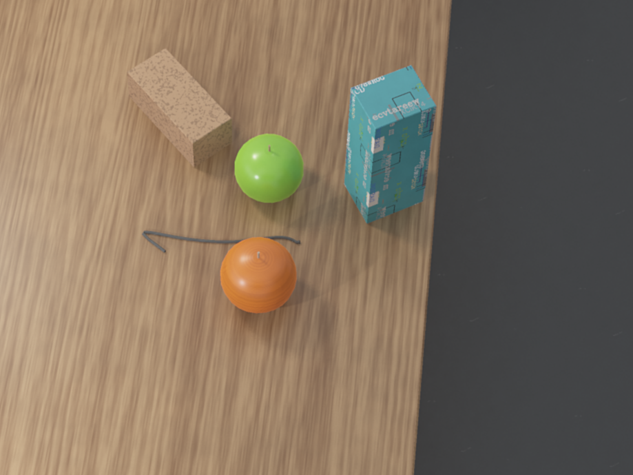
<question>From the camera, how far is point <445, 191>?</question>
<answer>approximately 10.1 feet</answer>
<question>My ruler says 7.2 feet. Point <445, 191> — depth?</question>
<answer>7.2 feet</answer>
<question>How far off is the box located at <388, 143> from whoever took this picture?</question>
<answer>approximately 5 feet</answer>
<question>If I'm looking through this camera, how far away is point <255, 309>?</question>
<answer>approximately 5 feet</answer>
